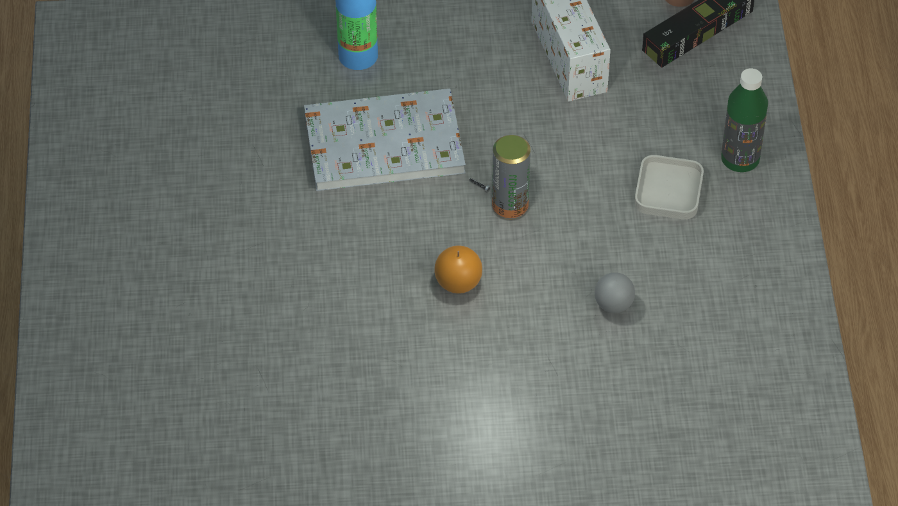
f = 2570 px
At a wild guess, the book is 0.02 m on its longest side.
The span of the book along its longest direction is 0.22 m.
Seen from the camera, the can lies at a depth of 3.63 m.
